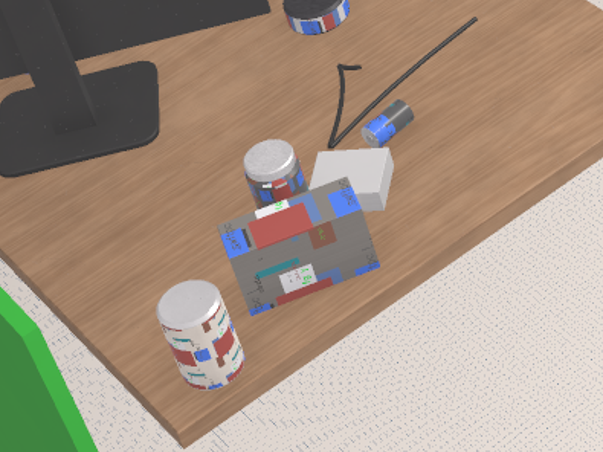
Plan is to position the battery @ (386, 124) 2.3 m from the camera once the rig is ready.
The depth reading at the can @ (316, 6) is 2.9 m.
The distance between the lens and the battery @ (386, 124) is 2.7 m.
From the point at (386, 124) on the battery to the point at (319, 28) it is 0.25 m.
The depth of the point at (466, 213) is 2.6 m.
